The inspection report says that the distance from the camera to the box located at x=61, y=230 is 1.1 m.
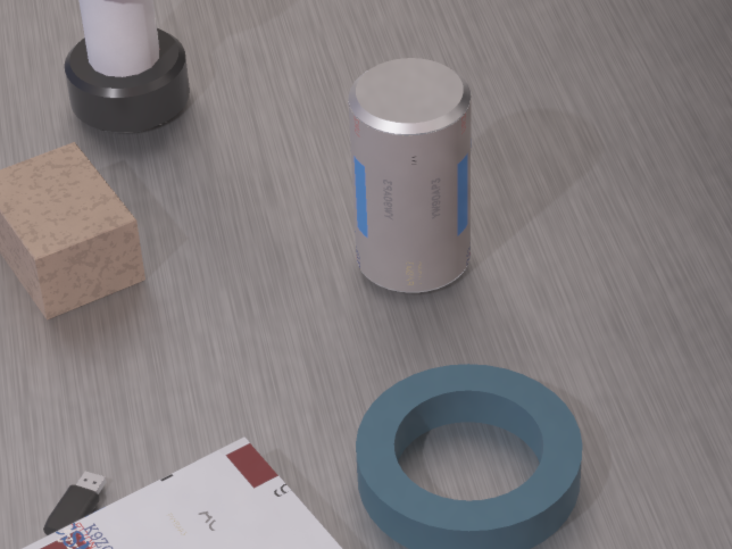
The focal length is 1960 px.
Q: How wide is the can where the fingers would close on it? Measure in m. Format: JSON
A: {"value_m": 0.064}
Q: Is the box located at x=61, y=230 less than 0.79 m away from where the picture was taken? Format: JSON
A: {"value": false}
